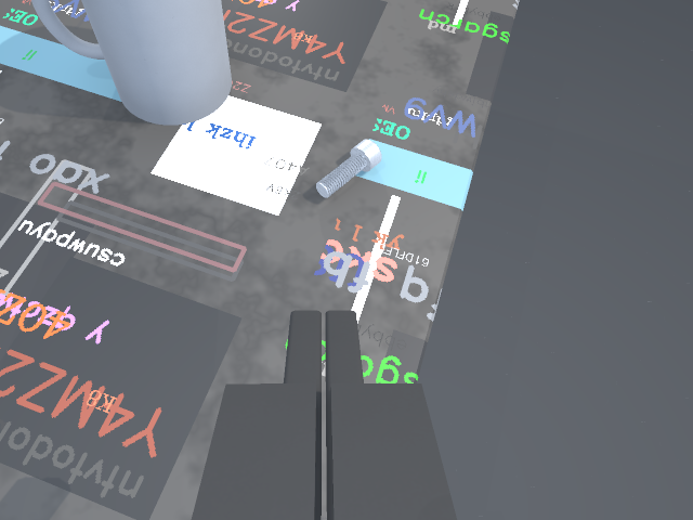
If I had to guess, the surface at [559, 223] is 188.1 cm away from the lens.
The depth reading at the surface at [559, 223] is 142.7 cm.
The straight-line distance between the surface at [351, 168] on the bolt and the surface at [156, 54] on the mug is 13.6 cm.
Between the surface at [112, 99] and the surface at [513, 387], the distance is 108.2 cm.
